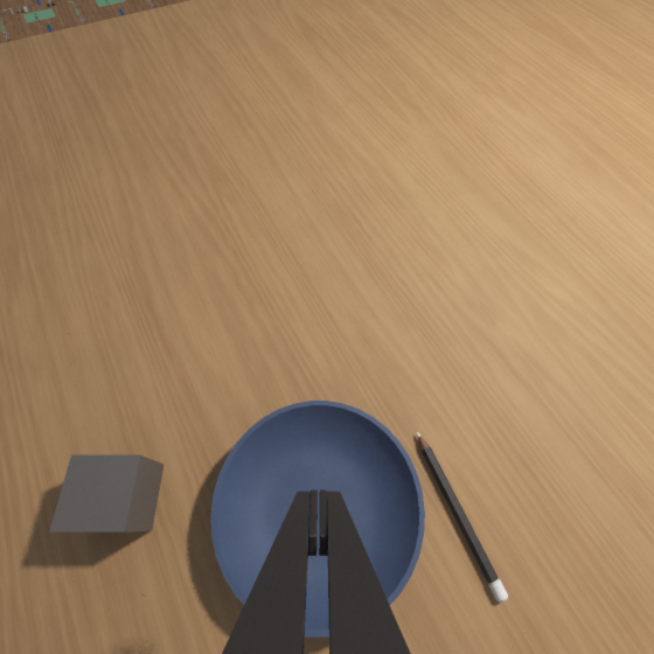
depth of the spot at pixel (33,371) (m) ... 0.27
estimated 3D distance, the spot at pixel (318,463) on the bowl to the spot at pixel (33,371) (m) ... 0.21
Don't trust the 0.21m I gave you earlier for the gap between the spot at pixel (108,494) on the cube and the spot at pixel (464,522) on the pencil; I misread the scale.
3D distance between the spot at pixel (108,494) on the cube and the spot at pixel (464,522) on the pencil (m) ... 0.2
